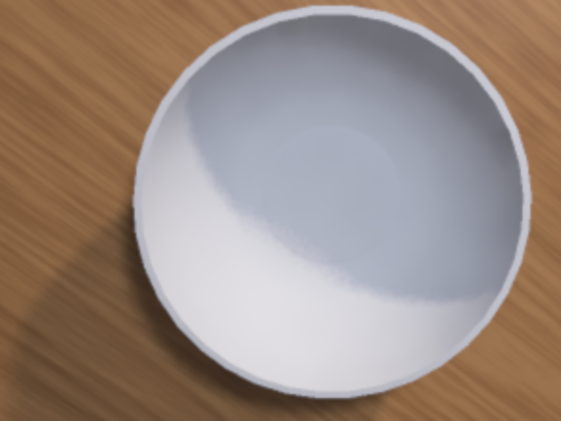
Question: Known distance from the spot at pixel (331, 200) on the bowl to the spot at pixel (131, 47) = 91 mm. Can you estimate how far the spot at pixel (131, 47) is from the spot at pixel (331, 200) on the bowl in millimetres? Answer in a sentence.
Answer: In the real scene, the spot at pixel (331, 200) on the bowl and the spot at pixel (131, 47) are separated by 91 mm, point to point.

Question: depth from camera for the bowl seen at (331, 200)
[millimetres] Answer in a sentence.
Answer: The distance from the camera to the bowl seen at (331, 200) is 276 mm.

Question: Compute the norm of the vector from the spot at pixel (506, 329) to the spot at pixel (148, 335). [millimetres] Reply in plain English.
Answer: Straight-line distance, the spot at pixel (506, 329) to the spot at pixel (148, 335): 143 mm.

